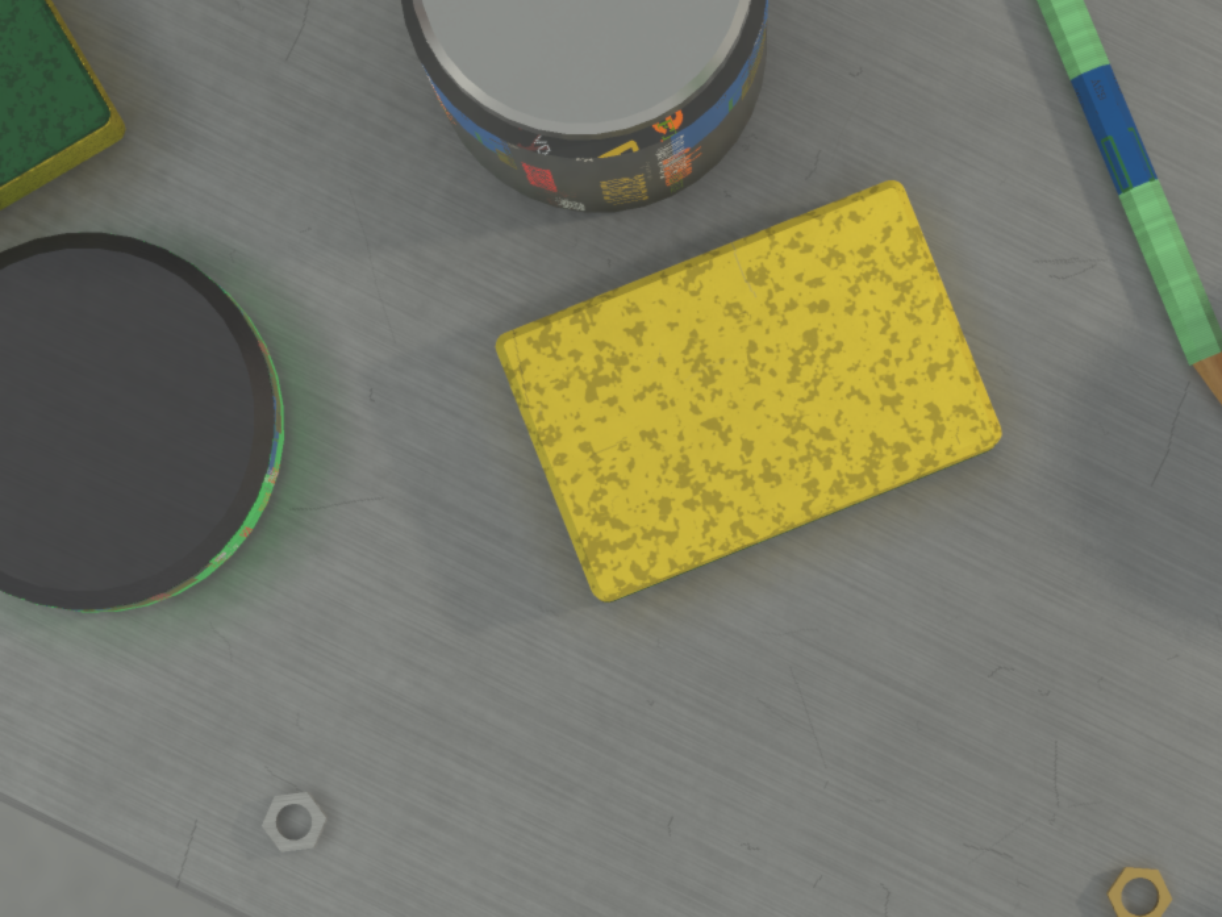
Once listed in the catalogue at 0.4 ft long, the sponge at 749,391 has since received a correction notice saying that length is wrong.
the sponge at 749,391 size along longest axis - 0.3 ft
